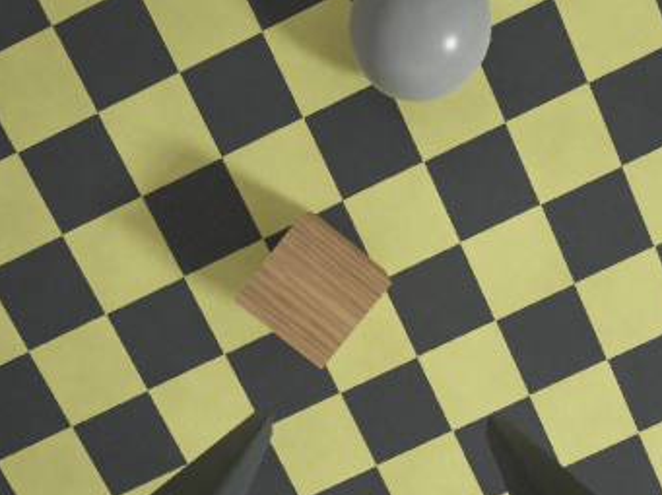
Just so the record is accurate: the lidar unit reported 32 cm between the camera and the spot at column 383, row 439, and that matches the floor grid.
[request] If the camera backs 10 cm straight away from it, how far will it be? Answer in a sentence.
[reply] That comes to 42 cm.
